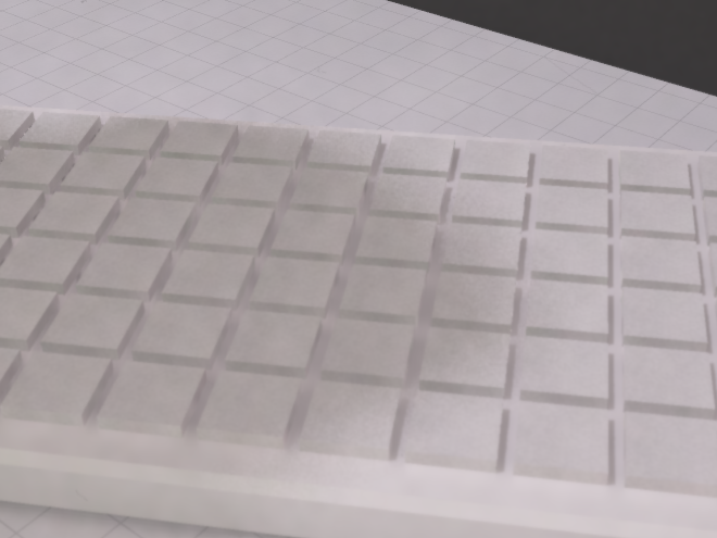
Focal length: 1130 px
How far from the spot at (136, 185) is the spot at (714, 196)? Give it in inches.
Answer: ~5.5 inches
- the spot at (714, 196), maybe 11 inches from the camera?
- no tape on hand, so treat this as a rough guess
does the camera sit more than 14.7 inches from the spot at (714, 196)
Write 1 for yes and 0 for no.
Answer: 0
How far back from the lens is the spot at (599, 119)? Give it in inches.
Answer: ~12.9 inches
